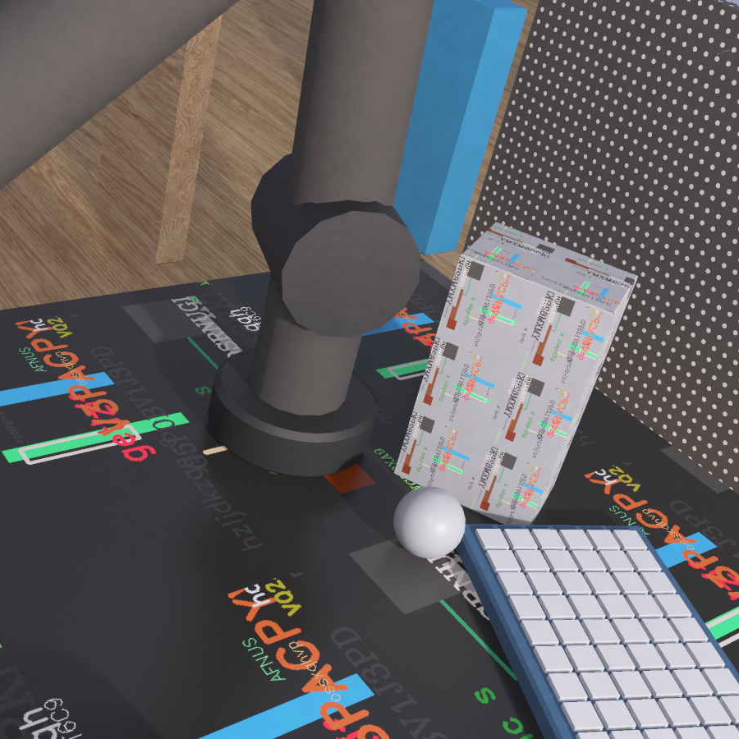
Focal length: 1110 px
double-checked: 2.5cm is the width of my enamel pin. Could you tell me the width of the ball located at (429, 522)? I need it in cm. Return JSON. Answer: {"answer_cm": 4.2}
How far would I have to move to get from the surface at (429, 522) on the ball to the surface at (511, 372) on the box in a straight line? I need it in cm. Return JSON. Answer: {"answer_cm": 10.4}
